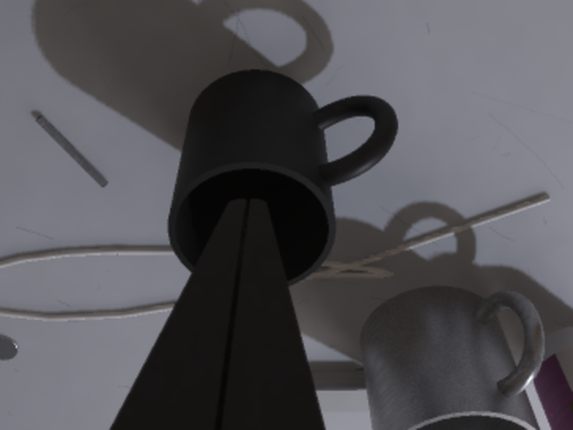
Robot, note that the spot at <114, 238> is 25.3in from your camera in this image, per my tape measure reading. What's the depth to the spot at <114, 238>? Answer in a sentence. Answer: The spot at <114, 238> sits 25.3in from the camera.
